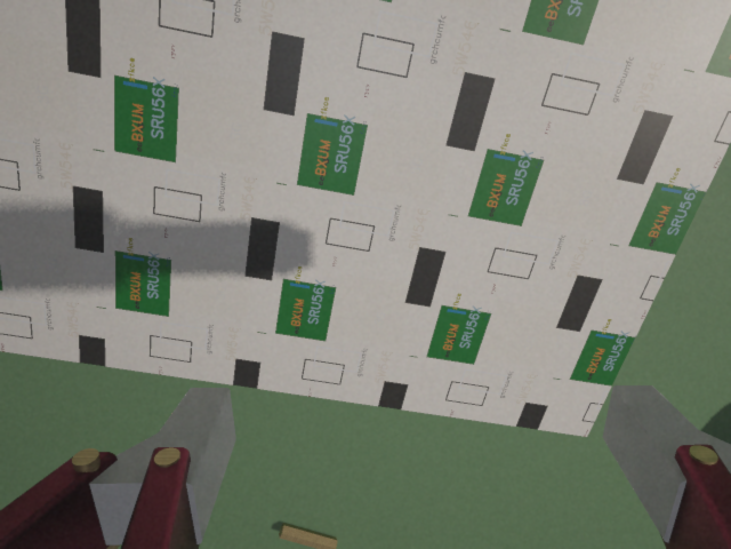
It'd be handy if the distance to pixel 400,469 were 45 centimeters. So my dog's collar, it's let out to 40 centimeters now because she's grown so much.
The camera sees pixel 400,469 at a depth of 28 centimeters.
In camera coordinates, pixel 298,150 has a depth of 21 centimeters.
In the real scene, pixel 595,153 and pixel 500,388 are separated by 11 centimeters, point to point.
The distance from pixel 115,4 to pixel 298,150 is 8 centimeters.
